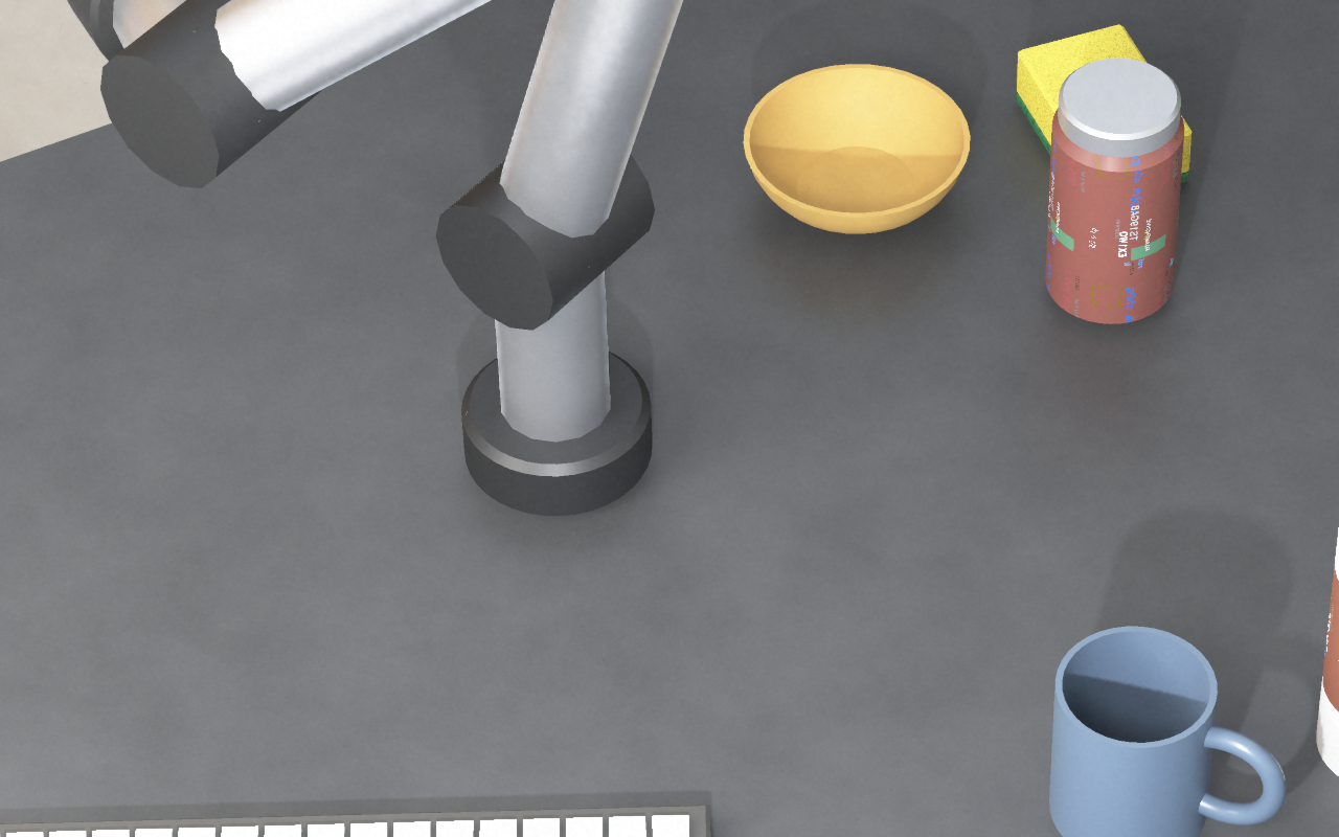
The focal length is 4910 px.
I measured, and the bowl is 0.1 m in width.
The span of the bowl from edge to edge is 0.1 m.
